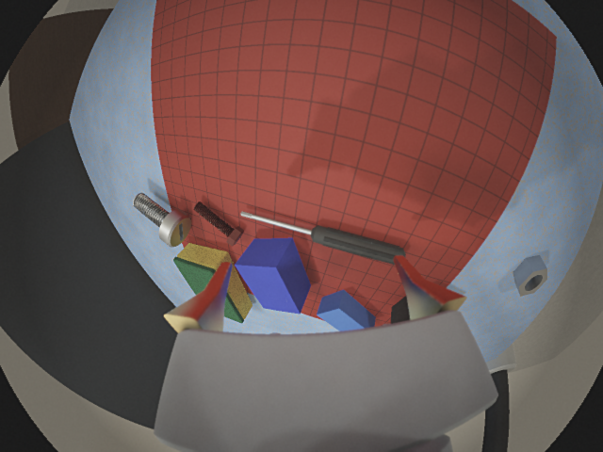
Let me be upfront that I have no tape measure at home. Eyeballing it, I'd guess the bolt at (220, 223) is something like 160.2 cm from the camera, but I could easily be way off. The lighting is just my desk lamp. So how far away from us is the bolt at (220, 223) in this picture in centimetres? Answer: ~16.9 centimeters
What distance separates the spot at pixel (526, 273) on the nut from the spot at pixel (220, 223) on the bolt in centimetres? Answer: ~26.8 centimeters
